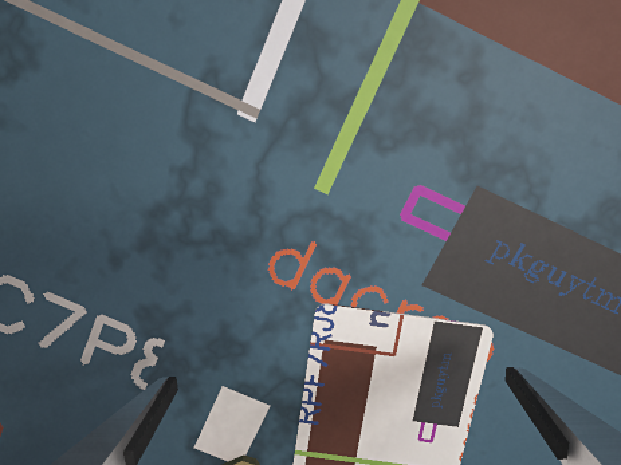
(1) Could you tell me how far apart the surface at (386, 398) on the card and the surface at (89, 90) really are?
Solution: 125 mm
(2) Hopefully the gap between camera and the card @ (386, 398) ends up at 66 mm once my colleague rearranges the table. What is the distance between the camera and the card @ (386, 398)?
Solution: 137 mm
